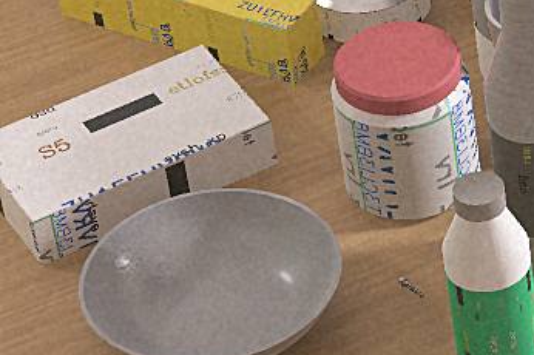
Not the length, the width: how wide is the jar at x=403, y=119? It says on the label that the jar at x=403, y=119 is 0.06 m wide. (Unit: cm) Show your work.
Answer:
Real size ≈ 6.0 cm (your figure)
No estimate is needed, so the answer is 6.0 cm.
